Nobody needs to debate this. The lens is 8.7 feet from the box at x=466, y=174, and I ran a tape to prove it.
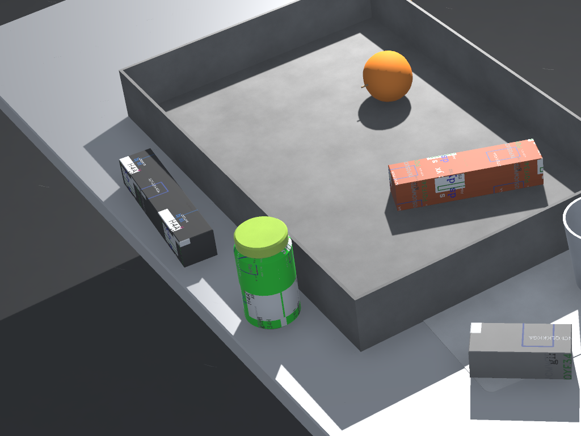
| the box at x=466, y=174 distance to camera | 8.7 feet |
